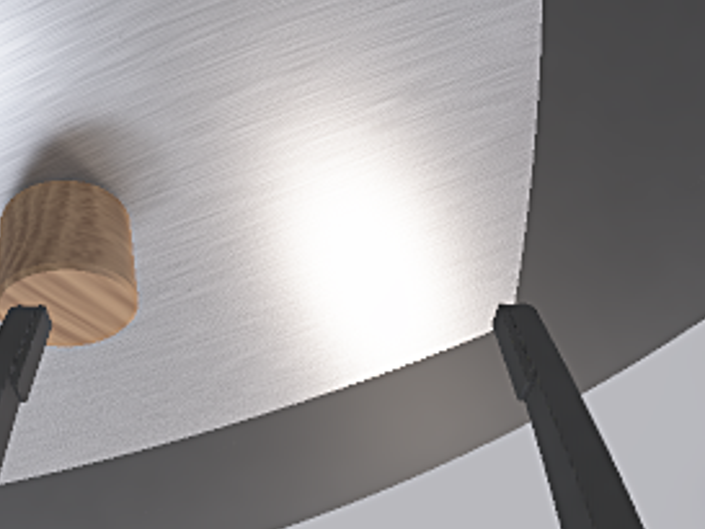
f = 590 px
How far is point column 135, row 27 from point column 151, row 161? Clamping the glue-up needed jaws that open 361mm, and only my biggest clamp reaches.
Approx. 44mm.
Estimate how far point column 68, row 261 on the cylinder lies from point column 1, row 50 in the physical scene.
Approx. 55mm.
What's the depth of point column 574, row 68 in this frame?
Approx. 184mm.
